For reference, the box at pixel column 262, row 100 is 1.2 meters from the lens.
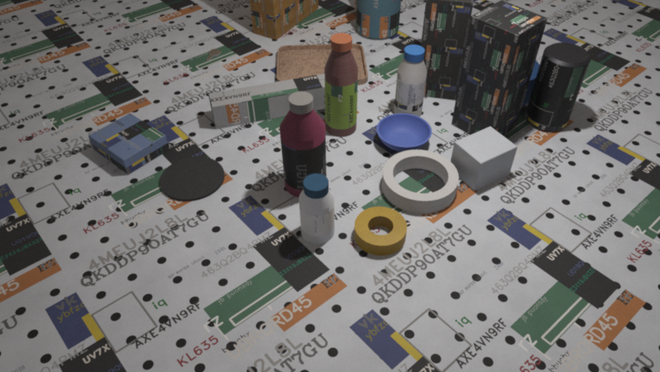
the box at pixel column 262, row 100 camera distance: 1.2 meters.
